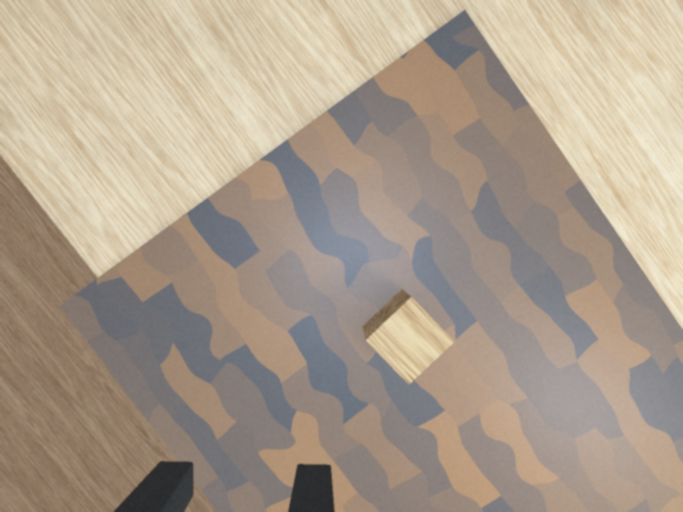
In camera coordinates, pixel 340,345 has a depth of 35 centimetres.
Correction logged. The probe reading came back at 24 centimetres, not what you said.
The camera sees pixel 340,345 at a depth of 24 centimetres.
